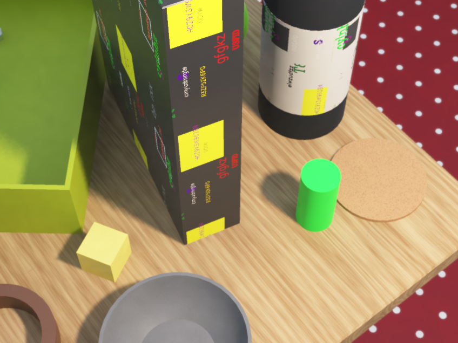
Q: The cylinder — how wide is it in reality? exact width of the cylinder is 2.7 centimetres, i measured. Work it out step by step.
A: Real size ≈ 2.7 cm (from the question)
There's nothing to calculate: the width is 2.7 cm.
